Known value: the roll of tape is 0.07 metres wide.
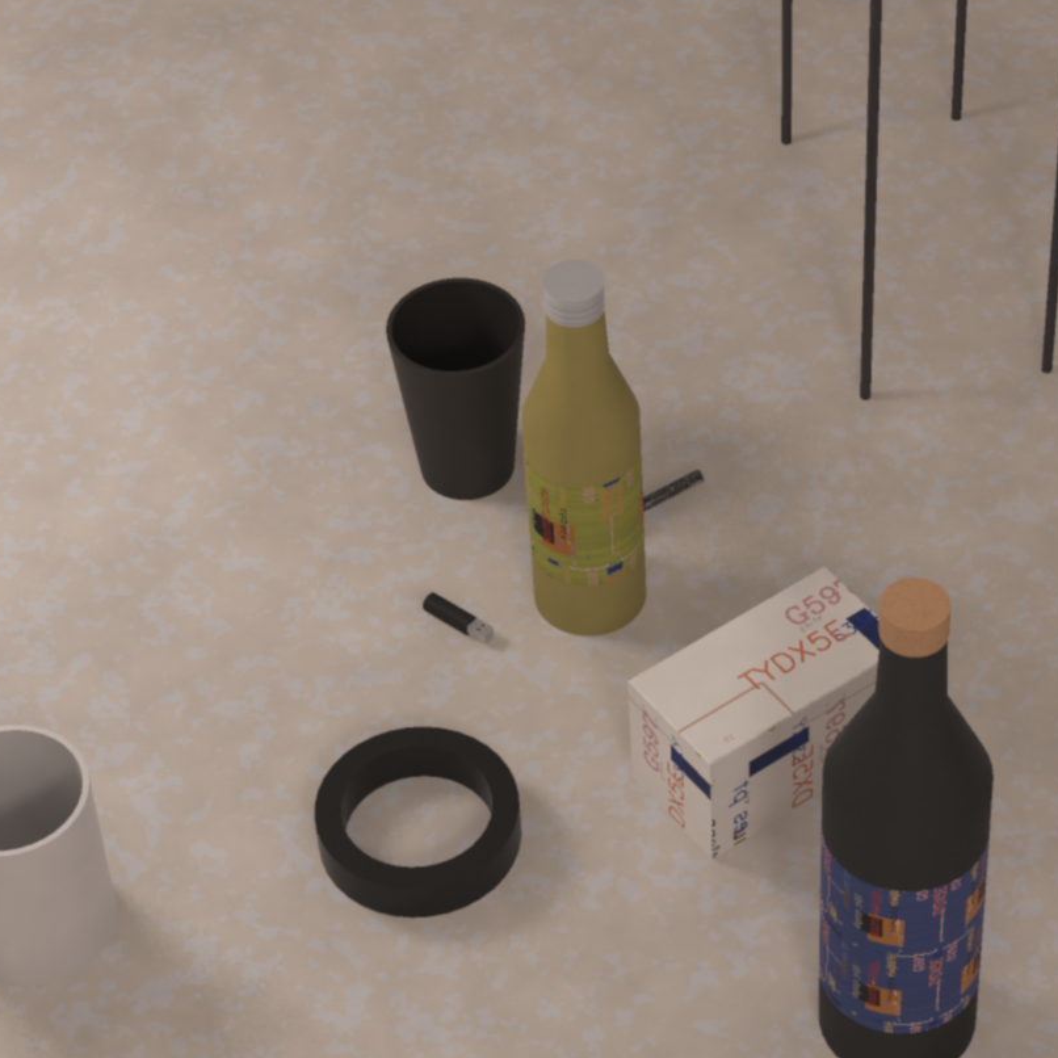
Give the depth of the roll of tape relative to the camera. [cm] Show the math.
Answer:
True span = 7.0 cm, as given
Edges: (316, 830), (519, 813)
Apparent span = sqrt((519 - 316)**2 + (830 - 813)**2) = 204 px
Focal length ~ 3710 px
Distance = focal length * true span / apparent span = 3710 * 7.0 / 204 = 127.3 cm
